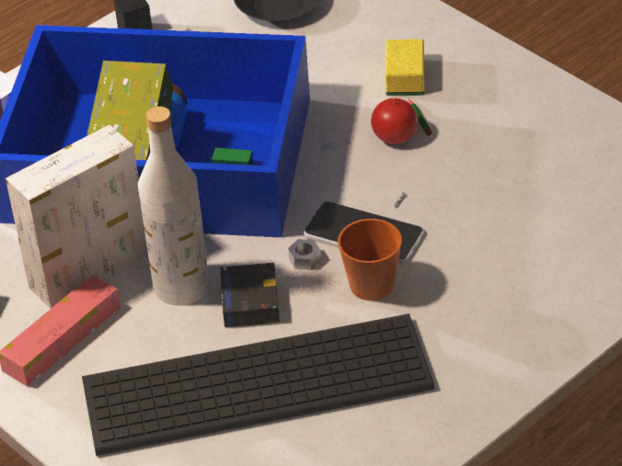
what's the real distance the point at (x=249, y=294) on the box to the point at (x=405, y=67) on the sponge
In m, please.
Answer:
About 0.5m apart.
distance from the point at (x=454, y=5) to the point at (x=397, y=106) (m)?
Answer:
It comes to 1.44m.
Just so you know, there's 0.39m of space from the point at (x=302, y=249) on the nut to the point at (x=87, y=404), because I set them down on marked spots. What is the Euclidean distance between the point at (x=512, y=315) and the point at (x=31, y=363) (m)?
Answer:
I get 0.63m.
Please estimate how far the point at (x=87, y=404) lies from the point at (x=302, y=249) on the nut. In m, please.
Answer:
0.39m
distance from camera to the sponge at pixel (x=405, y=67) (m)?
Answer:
3.03m.
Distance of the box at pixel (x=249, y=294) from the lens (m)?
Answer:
2.71m from the camera.
